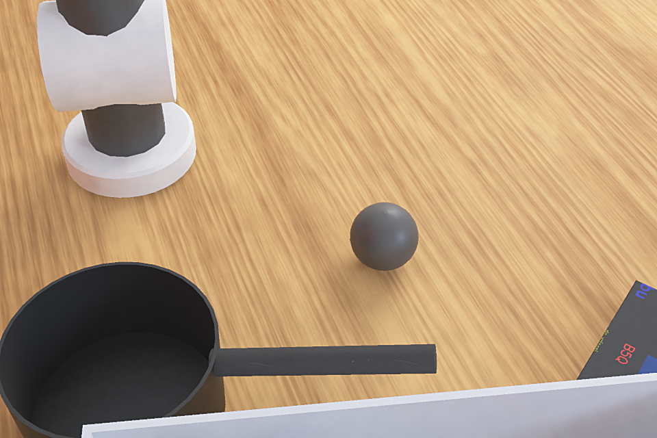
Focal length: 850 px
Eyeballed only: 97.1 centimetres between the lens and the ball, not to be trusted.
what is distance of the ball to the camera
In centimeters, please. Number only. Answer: 78.7
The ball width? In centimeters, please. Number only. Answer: 6.4
